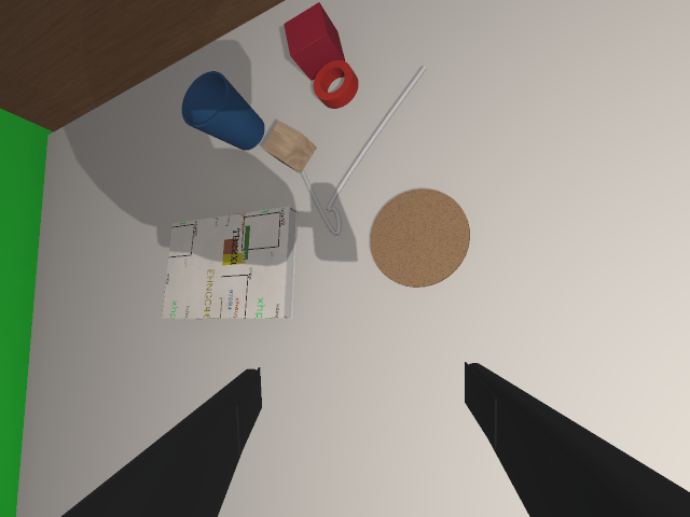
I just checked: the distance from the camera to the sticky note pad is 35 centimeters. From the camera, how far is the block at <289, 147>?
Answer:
45 centimeters
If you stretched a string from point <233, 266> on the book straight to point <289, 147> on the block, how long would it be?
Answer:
15.6 centimeters
